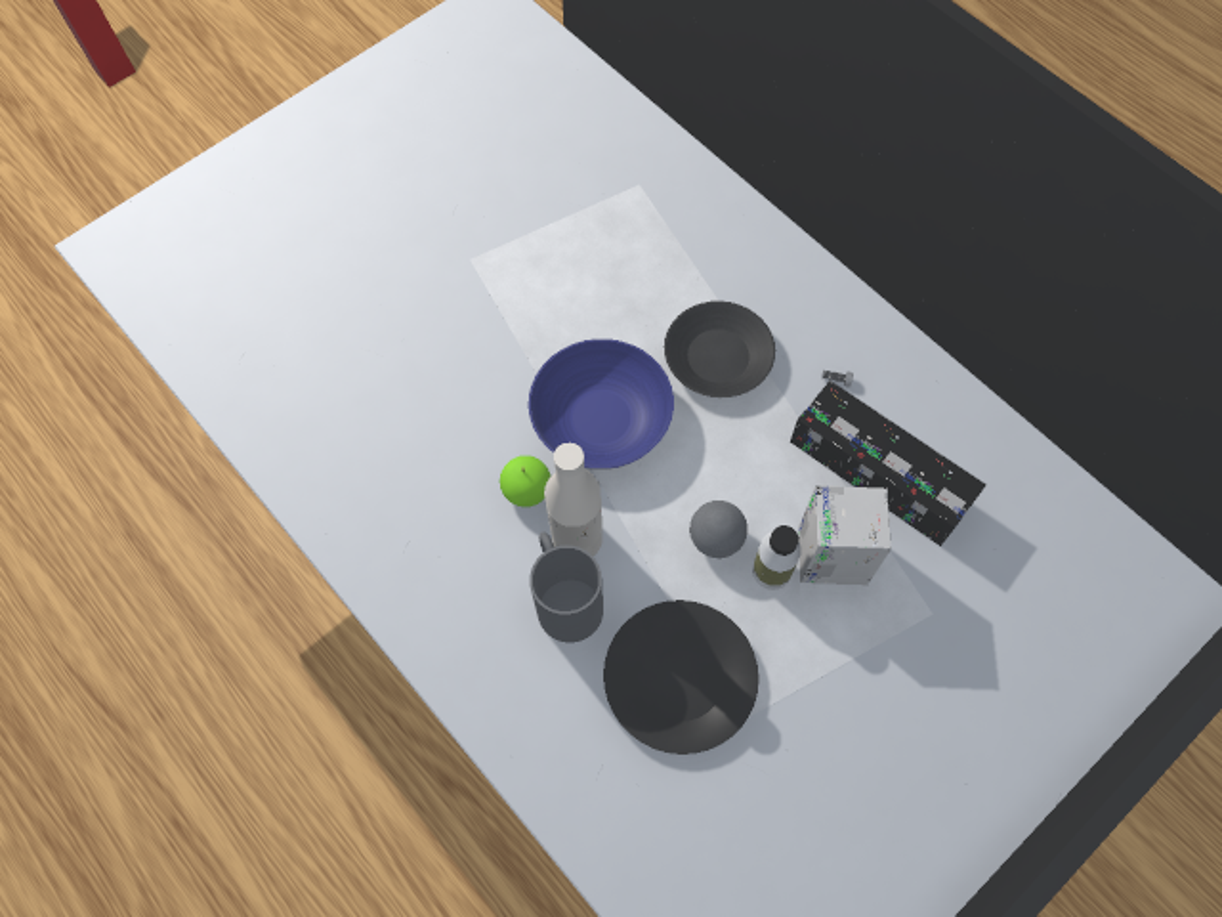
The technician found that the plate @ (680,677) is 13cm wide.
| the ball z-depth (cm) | 93.9 |
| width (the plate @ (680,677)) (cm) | 13 |
